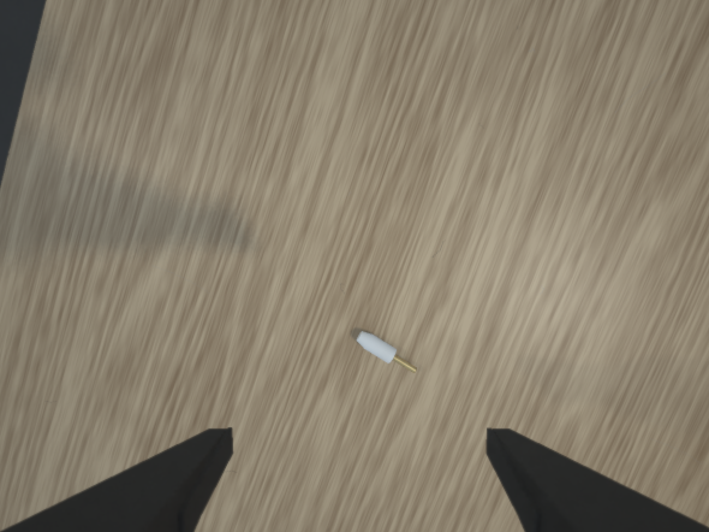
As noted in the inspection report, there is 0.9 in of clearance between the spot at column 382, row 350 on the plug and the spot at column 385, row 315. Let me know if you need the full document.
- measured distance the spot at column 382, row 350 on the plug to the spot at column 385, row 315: 0.9 in
